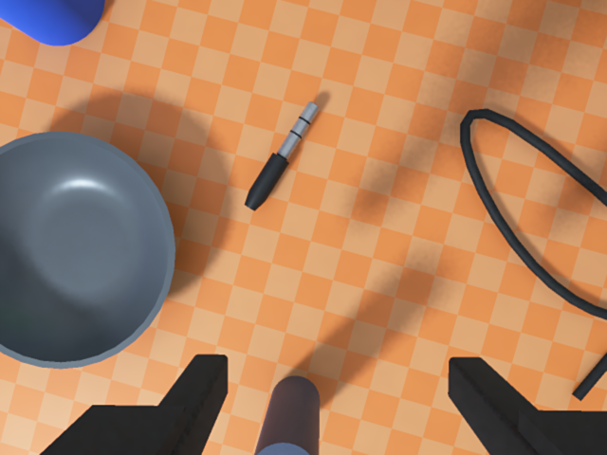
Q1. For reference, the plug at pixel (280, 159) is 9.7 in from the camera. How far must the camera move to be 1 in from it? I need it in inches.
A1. 8.7 in.

